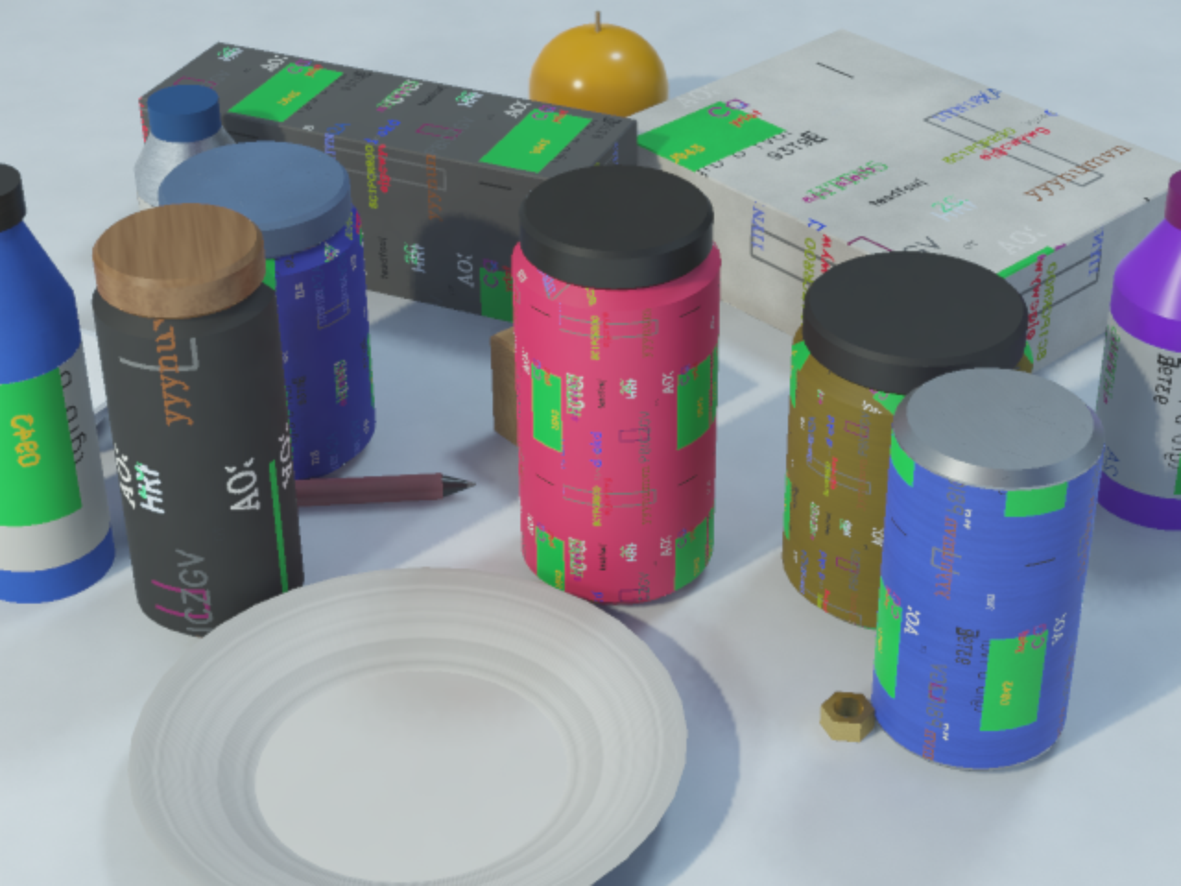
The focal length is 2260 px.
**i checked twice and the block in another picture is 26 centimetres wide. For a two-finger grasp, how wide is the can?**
Edge to edge, the can spans 6.3 centimetres.

